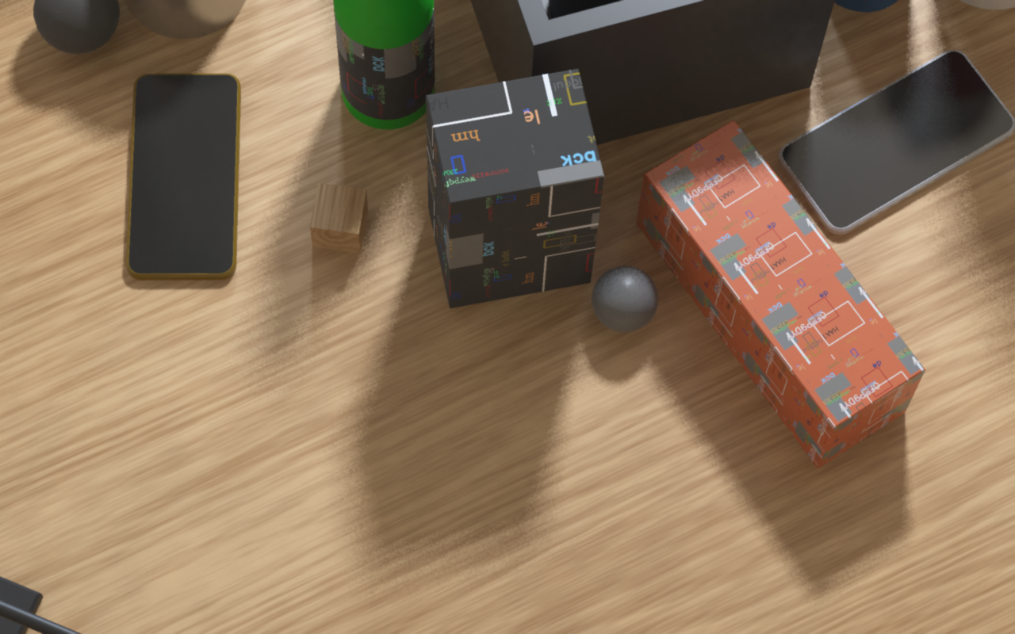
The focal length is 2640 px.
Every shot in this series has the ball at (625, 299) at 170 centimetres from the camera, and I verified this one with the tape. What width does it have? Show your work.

Depth = 170.0 cm (given)
Edge pixels: (601, 322), (648, 275)
Size in the image = sqrt((648 - 601)**2 + (322 - 275)**2) = 66 px
Real size = depth * size in the image / focal length = 170.0 * 66 / 2640 = 4.2 cm
